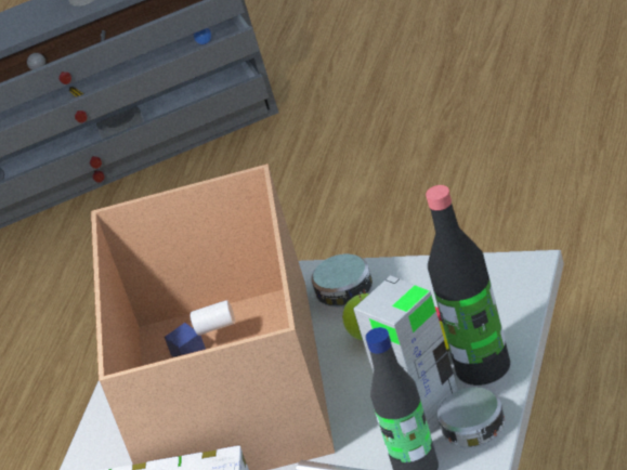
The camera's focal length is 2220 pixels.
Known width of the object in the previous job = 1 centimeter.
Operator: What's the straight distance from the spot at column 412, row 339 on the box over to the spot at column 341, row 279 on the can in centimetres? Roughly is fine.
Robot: 35
